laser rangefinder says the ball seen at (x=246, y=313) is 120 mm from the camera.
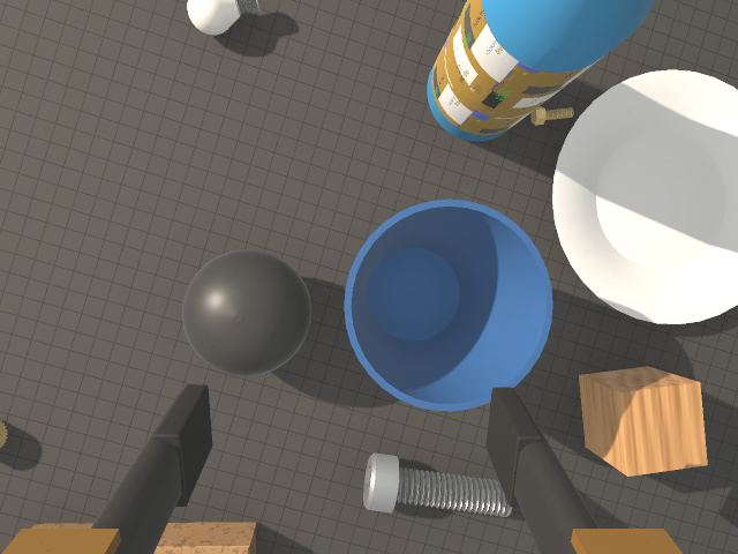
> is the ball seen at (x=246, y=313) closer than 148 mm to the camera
yes
